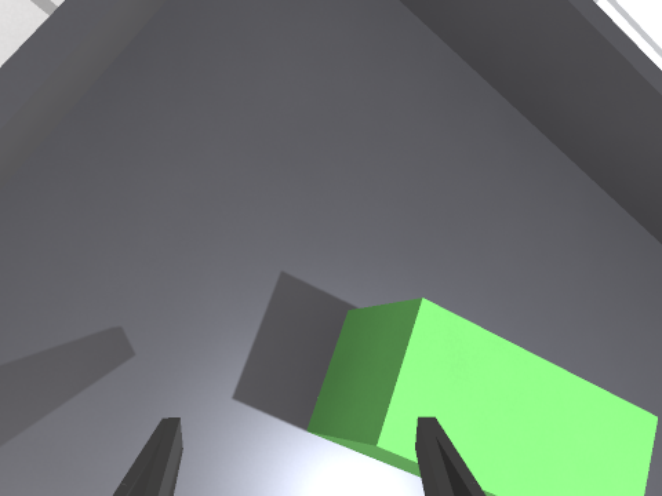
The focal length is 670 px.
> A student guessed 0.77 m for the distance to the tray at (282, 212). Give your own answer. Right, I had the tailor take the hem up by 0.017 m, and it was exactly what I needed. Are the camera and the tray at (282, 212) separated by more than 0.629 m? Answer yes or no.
No
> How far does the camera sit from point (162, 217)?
0.179 m
